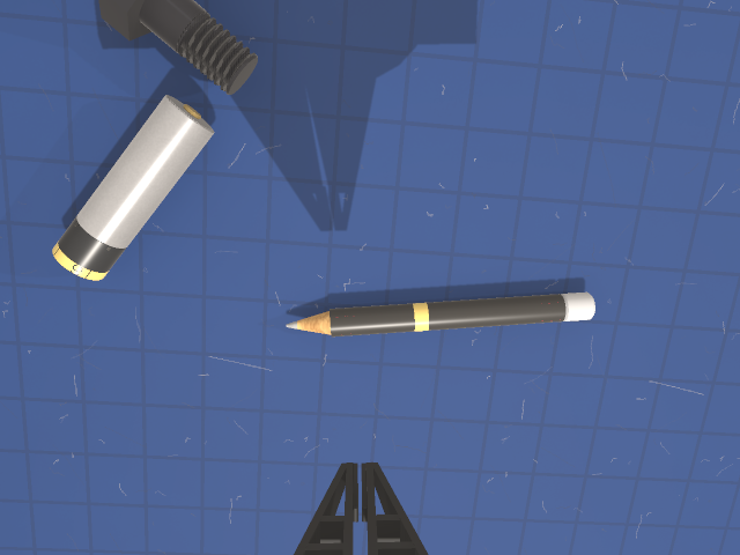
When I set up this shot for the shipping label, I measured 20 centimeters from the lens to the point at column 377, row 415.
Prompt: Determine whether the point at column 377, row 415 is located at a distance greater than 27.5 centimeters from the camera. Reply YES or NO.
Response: NO

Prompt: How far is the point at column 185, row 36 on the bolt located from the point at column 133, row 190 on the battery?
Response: I get 4.6 centimeters.

